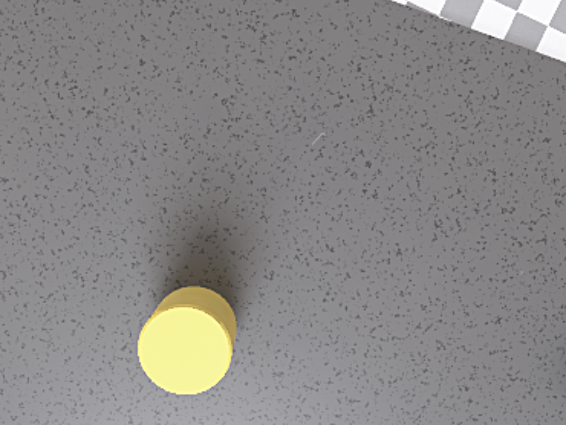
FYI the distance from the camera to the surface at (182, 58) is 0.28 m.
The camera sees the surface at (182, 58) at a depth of 0.28 m.
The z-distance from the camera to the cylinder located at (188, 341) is 0.257 m.
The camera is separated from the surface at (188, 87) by 0.281 m.
